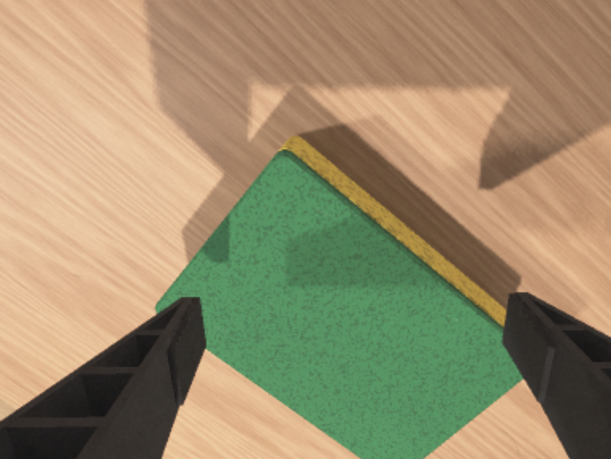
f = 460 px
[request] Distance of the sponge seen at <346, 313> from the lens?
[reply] 0.148 metres
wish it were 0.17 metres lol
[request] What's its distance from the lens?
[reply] 0.148 metres
